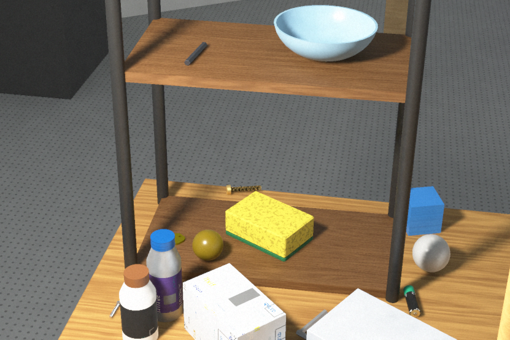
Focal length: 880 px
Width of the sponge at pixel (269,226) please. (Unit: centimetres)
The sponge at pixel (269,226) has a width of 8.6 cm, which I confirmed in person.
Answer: 8.6
